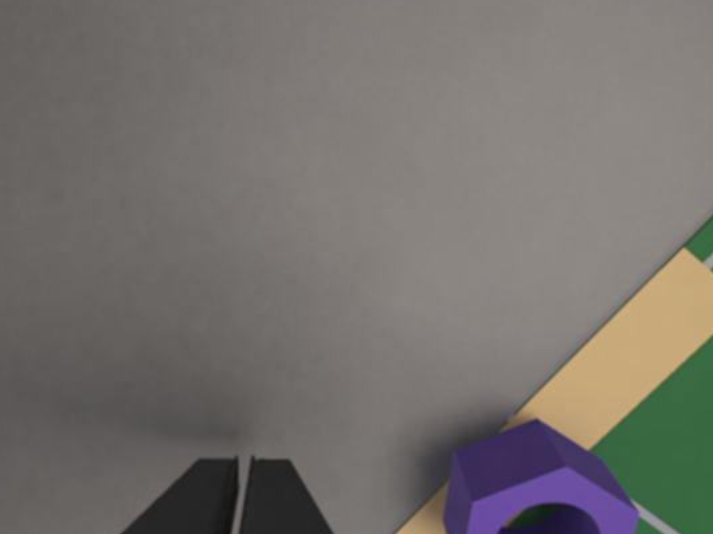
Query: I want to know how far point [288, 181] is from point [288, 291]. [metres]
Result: about 0.017 meters
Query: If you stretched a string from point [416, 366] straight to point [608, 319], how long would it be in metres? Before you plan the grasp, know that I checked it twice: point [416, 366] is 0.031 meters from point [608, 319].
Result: 0.031 meters
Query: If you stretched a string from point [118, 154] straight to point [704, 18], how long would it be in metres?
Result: about 0.083 meters
